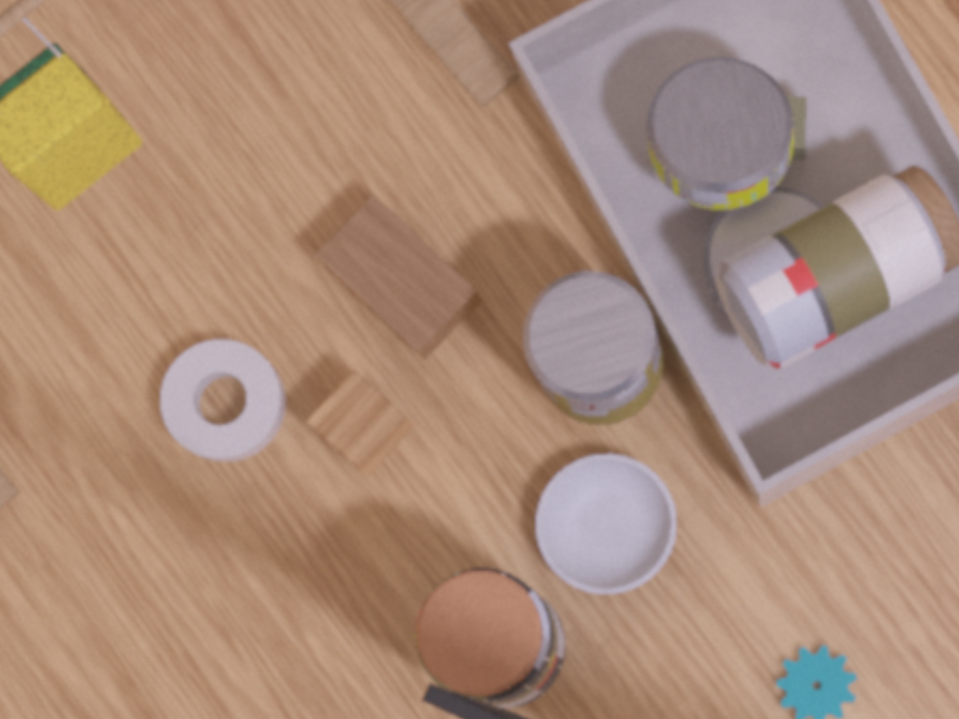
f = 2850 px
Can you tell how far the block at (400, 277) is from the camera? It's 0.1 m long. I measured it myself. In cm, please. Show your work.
True size: about 10.0 cm (your figure)
Endpoints: (343, 224), (454, 328)
Size in the image = sqrt((454 - 343)^2 + (328 - 224)^2) = 152 px
Depth = focal length * true size / size in the image = 2850 * 10.0 / 152 = 187.5 cm
